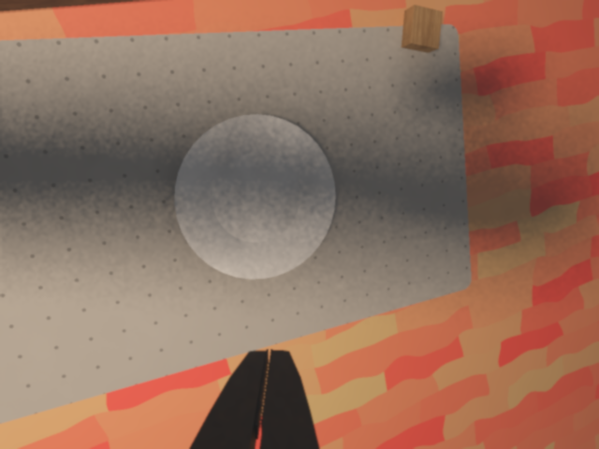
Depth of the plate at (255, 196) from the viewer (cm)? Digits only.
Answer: 38.1
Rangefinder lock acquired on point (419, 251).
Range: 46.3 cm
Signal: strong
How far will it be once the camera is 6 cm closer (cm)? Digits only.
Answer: 40.3
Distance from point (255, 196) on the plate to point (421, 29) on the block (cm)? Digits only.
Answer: 23.8
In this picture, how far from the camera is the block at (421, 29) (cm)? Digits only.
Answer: 40.7
